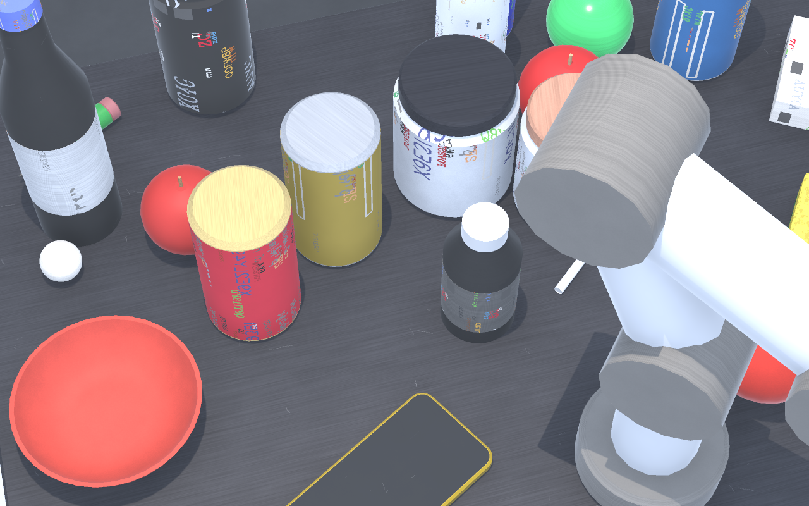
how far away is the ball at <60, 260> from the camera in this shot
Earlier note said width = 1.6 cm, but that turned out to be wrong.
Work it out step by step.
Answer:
Real span ≈ 2.9 cm
Edge pixels: (39, 261), (81, 261)
Span in the image = 81 - 39 = 42 px
Focal length ≈ 1480 px
Distance = focal length × real span / span in the image = 1480 × 2.9 / 42 = 102.2 cm
